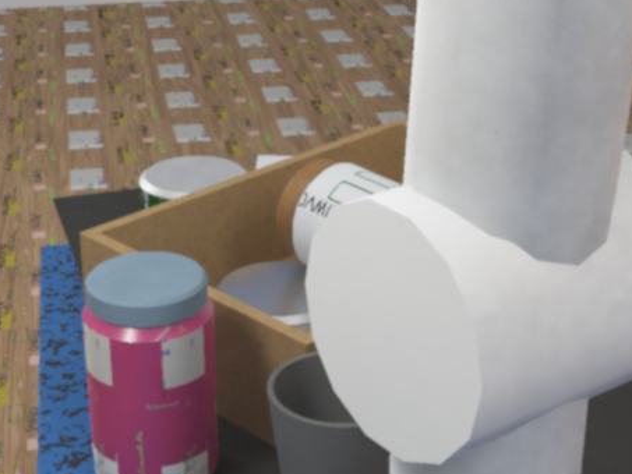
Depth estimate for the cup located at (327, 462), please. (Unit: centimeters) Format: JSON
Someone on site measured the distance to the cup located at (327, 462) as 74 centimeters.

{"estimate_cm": 74}

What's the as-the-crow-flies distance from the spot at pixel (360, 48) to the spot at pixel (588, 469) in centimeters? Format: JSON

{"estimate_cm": 483}

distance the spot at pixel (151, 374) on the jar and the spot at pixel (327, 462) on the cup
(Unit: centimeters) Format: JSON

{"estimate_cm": 12}

